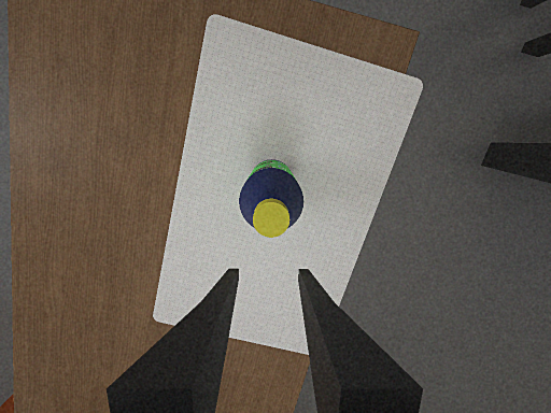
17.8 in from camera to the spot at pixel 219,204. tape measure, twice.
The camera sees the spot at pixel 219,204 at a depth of 17.8 in.
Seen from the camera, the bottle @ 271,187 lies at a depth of 10.2 in.
